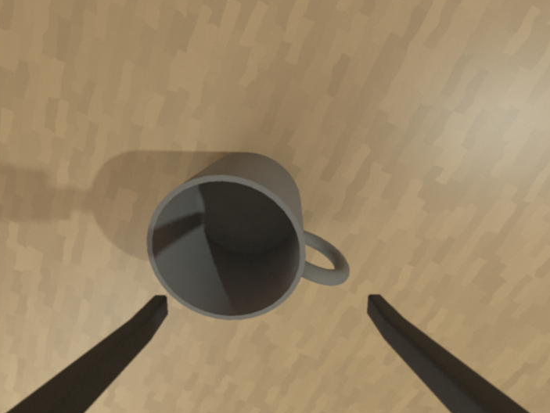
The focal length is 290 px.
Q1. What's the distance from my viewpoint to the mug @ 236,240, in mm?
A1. About 245 mm.

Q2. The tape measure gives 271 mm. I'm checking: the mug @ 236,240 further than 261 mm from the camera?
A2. Yes.

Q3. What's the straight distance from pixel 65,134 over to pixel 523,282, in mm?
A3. About 432 mm.

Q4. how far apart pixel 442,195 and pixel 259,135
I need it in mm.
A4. About 164 mm.

